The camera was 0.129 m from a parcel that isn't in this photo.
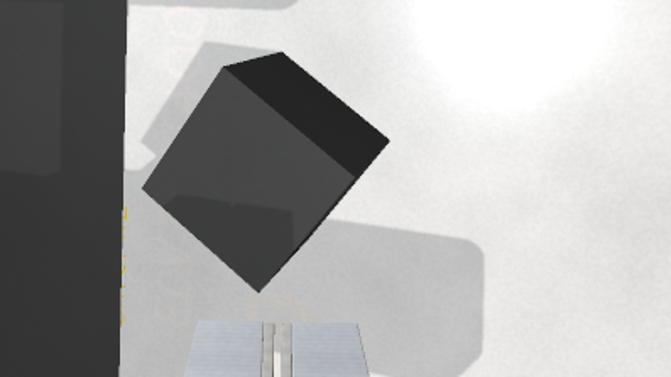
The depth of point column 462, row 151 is 0.137 m.
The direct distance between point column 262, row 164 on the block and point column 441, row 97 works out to 0.04 m.
